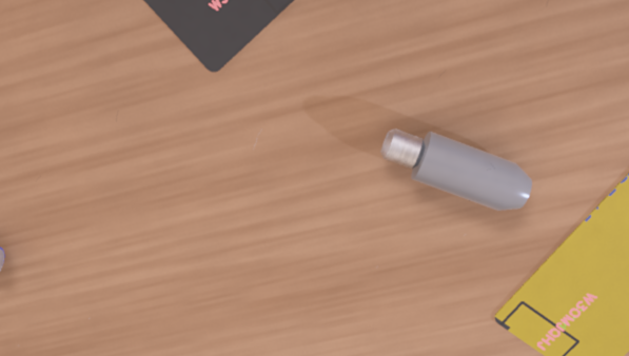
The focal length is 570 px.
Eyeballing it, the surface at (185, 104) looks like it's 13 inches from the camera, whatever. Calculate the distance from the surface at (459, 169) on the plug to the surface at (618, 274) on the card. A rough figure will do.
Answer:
Just about 3 inches.
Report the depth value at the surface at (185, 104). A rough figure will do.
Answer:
Around 9 inches.
